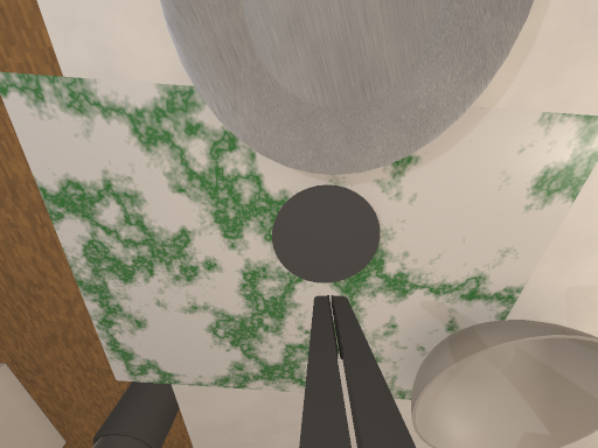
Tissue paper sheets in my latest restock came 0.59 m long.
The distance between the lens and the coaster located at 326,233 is 0.19 m.
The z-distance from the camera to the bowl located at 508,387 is 0.25 m.
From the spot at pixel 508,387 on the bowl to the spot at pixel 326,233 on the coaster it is 0.29 m.
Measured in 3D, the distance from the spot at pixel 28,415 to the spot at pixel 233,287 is 2.18 m.
